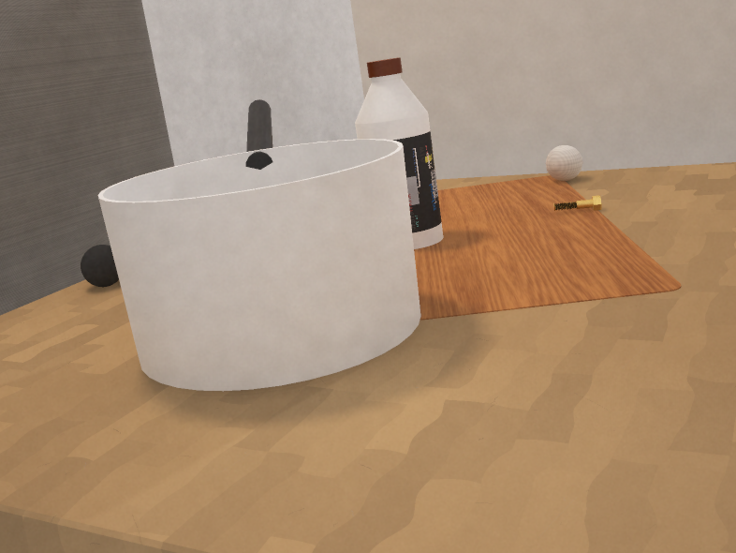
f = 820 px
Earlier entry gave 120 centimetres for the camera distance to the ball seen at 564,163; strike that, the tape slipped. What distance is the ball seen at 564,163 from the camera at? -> Around 90.3 centimetres.
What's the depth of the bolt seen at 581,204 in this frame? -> Around 77.2 centimetres.
